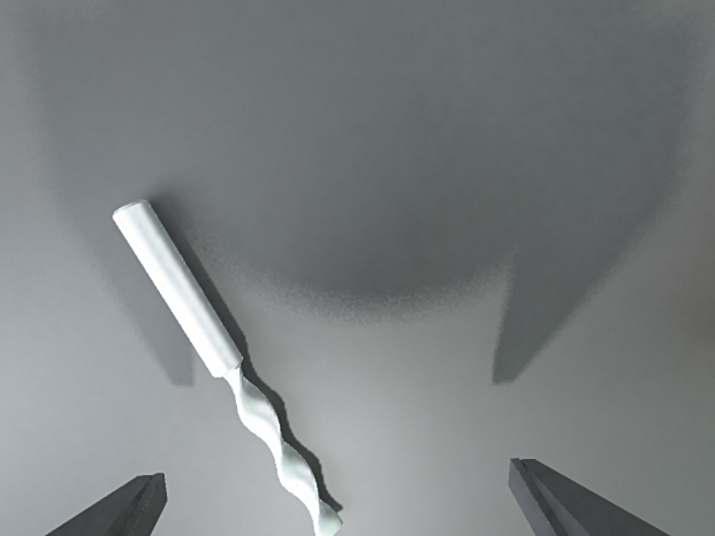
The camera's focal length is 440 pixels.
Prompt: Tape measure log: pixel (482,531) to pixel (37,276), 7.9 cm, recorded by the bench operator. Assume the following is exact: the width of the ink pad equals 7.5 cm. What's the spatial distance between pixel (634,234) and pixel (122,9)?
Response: Roughly 7.3 cm

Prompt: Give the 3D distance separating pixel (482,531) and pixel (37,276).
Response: 7.9 cm

